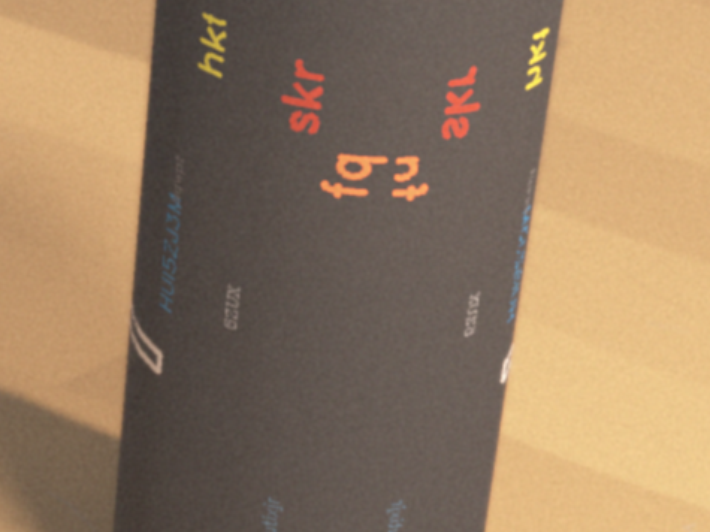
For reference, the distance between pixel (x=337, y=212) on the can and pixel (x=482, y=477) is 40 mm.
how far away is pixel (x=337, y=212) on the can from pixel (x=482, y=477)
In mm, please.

40 mm.

